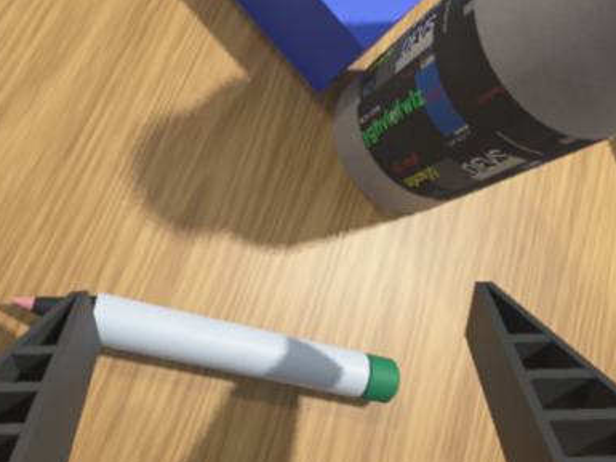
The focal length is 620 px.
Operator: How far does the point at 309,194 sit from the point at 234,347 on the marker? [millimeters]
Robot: 48 millimeters.
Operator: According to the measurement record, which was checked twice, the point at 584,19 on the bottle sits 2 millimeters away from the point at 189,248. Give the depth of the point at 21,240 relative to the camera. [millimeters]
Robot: 139 millimeters.
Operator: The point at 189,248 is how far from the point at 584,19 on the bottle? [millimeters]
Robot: I think there's been a mix-up: it looks like 99 millimeters, not 2 millimeters.
